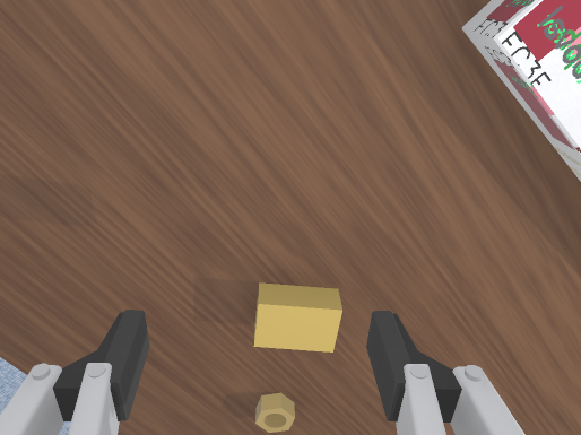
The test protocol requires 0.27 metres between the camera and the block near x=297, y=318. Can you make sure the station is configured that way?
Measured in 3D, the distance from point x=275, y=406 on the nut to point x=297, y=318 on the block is 0.07 metres.
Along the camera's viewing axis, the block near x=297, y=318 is 0.2 metres out.
